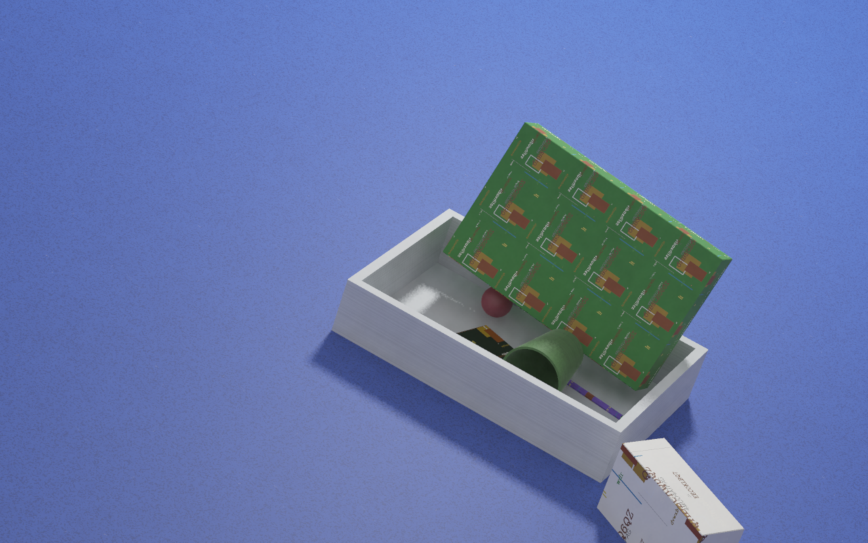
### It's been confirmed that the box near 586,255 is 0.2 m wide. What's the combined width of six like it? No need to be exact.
It works out to 1.2 m.

